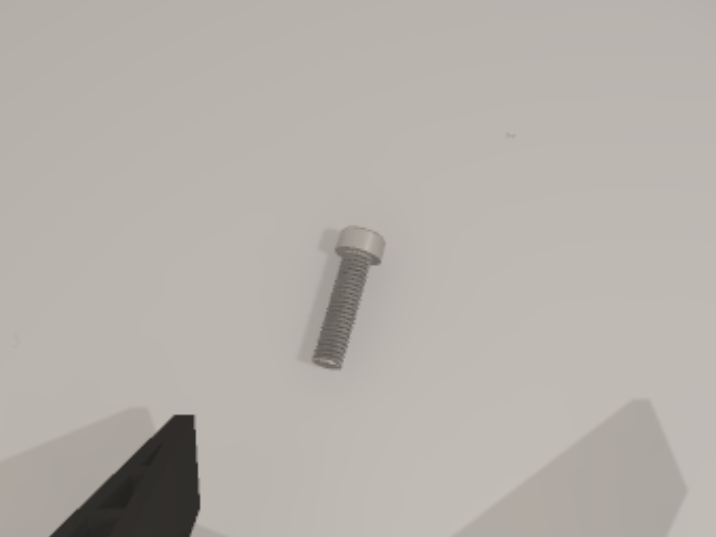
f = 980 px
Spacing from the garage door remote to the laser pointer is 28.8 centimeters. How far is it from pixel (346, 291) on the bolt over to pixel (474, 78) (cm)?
5.8 centimeters.
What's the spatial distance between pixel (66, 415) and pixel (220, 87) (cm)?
7.3 centimeters.
